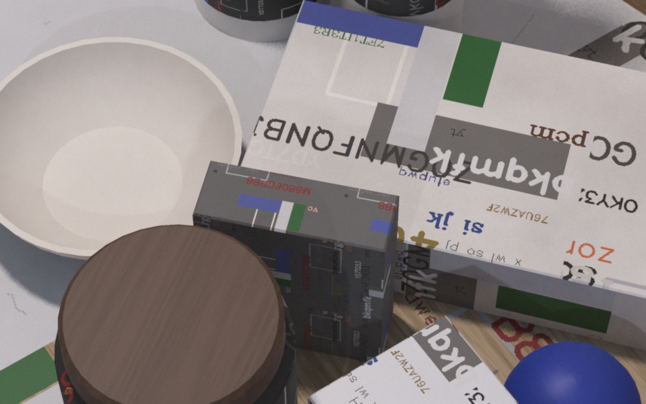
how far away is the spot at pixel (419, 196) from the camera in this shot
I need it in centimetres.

The depth is 76 cm.

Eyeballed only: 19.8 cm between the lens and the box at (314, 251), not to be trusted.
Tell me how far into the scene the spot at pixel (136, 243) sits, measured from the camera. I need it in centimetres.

About 63 cm.

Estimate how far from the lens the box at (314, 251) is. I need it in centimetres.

Roughly 69.9 cm.

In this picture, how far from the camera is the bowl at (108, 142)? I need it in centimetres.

Estimated at 82.3 cm.

